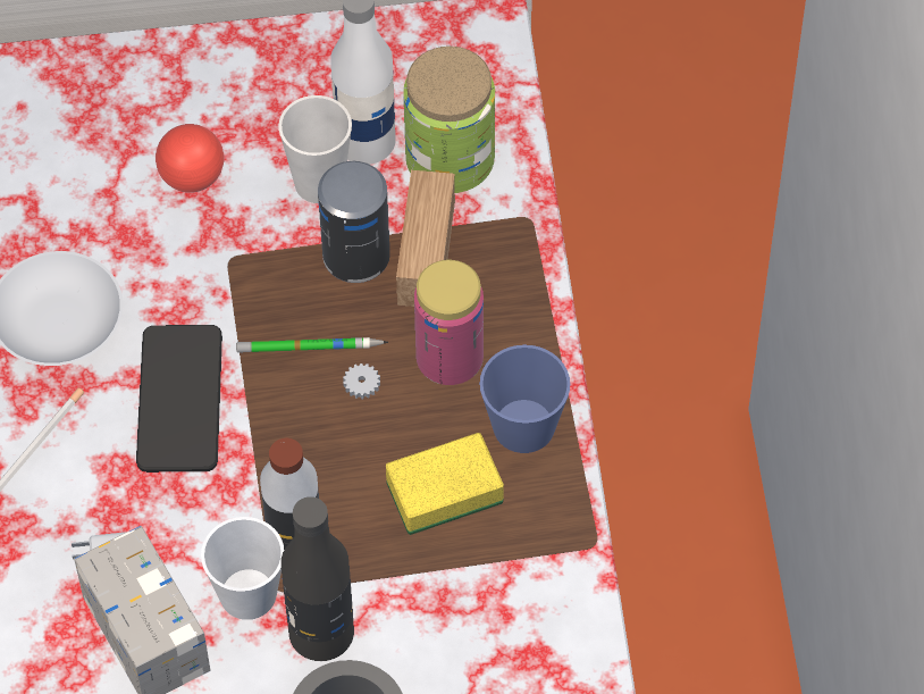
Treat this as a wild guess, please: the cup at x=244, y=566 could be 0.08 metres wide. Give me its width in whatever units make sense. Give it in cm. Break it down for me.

Depth ≈ 293.0 cm
Opposite edges: (202, 563), (281, 572)
Span in the image = √((281 - 202)² + (572 - 563)²) = 80 px
Focal length ≈ 3220 px
Real span = depth × span in the image / focal length = 293.0 × 80 / 3220 = 7.3 cm
